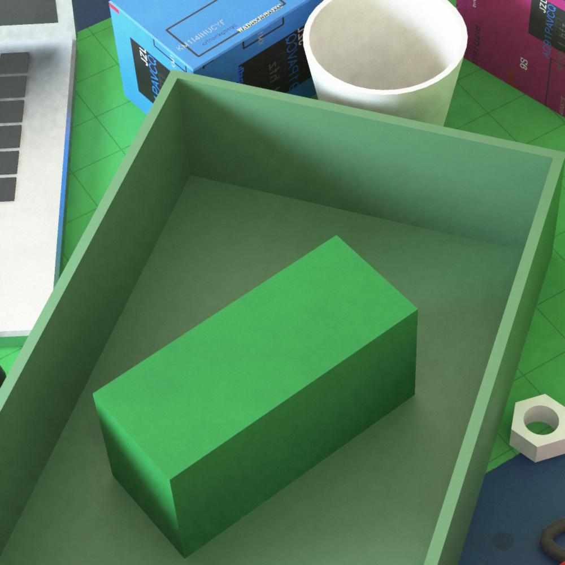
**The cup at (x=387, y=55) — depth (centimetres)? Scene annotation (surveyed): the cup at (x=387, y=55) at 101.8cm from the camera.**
It's 101.8 centimetres away.

